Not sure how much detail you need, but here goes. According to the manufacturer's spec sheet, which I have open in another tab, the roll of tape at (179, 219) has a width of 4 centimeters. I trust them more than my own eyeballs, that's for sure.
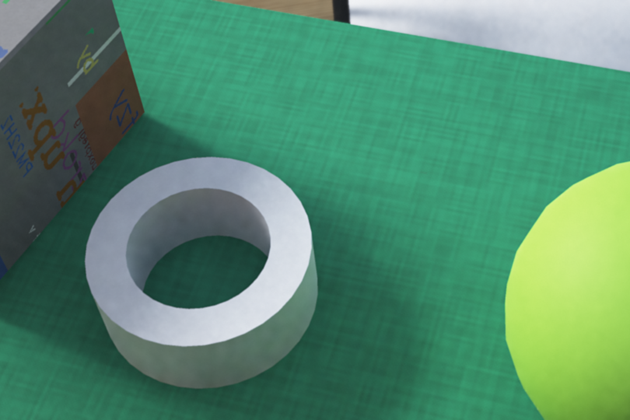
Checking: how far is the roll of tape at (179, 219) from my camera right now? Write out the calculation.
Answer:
True span: about 4.0 cm (from the question)
Edge pixels: (98, 308), (311, 237)
Span in pixels = sqrt((311 - 98)^2 + (308 - 237)^2) = 225 px
Focal length: about 1200 px
Depth = focal length * true span / span in pixels = 1200 * 4.0 / 225 = 21.3 cm
